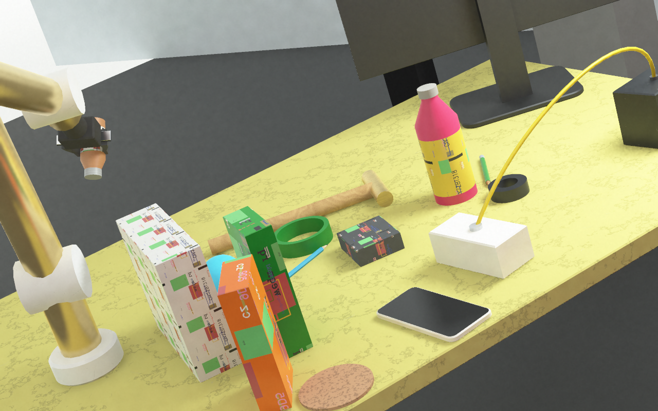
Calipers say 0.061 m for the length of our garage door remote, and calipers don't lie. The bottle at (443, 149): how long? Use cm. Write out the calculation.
Distance: about 185.2 cm
Opposite edges: (425, 84), (458, 203)
Apparent size = sqrt((458 - 425)^2 + (203 - 84)^2) = 123 px
Focal length: about 1240 px
True size = distance * apparent size / focal length = 185.2 * 123 / 1240 = 18.4 cm
